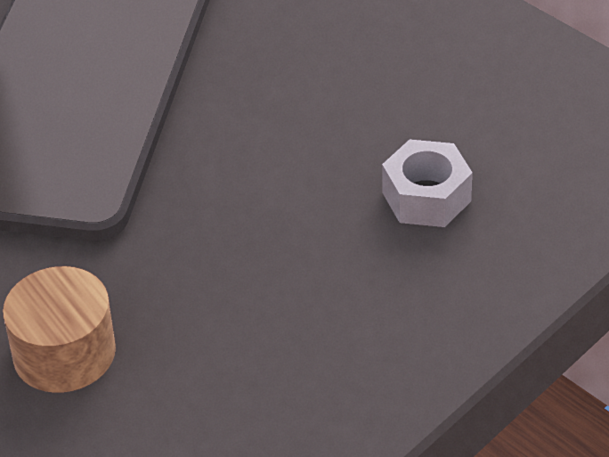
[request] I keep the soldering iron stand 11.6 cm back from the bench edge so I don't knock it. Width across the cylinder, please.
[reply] I'd estimate 3 cm.
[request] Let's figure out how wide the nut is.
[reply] About 2.9 cm across.
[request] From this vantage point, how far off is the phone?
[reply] That's 62.3 cm.
